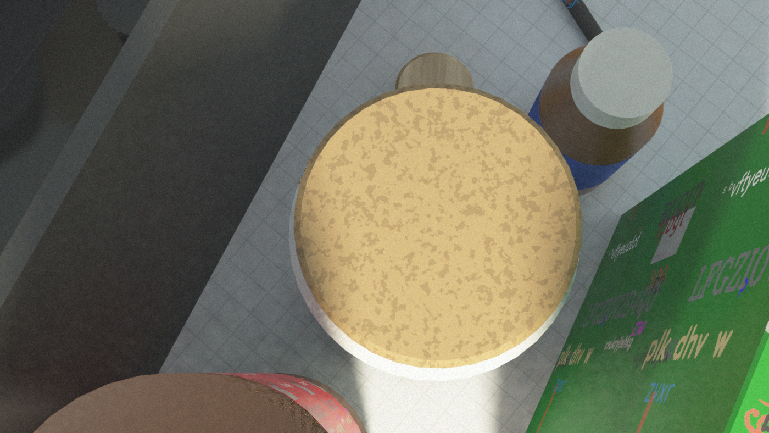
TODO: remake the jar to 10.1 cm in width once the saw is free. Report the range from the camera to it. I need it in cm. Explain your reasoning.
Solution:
Actual size ≈ 7.6 cm
Opposite edges: (302, 176), (571, 288)
Apparent size = √((571 − 302)² + (288 − 176)²) = 291 px
Focal length ≈ 900 px
Distance from the camera = focal length × actual size ÷ apparent size = 900 × 7.6 ÷ 291 = 23.5 cm
